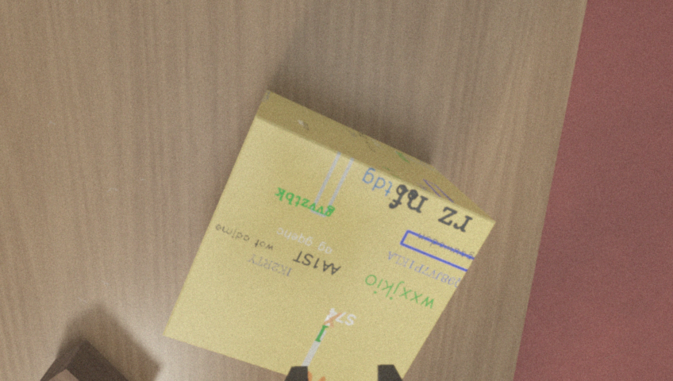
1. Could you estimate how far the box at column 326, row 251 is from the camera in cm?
18.6 centimeters
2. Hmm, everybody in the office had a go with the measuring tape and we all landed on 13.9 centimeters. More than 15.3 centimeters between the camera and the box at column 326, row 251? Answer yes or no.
no
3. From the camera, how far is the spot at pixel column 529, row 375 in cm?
25 centimeters
